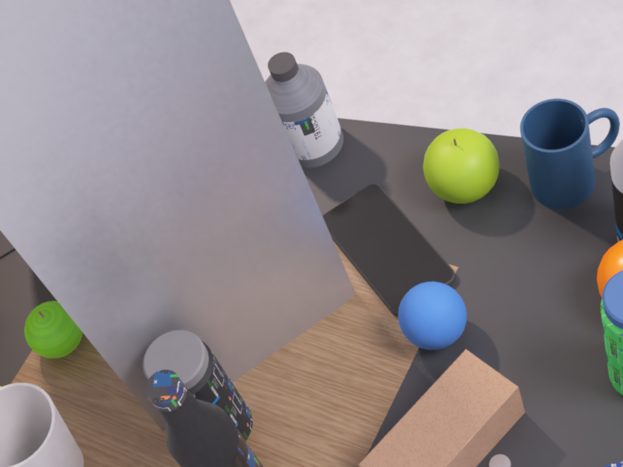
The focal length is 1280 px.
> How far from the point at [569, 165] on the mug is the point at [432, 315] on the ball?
Between the point at [432, 315] on the ball and the point at [569, 165] on the mug, the distance is 0.206 meters.
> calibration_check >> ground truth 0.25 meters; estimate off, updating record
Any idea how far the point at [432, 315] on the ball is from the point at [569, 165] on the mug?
Taking depth into account, the point at [432, 315] on the ball and the point at [569, 165] on the mug are 0.25 meters apart.
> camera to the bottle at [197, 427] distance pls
The bottle at [197, 427] sits 1.319 meters from the camera.
